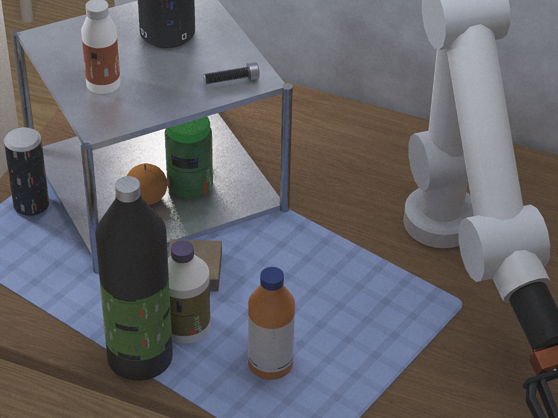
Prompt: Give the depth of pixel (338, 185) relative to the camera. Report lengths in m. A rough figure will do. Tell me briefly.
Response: I'd say 2.3 m.

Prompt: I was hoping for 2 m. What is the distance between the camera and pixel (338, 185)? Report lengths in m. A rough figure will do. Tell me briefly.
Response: Roughly 2.3 m.

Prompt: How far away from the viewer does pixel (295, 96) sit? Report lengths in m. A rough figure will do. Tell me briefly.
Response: About 2.4 m.

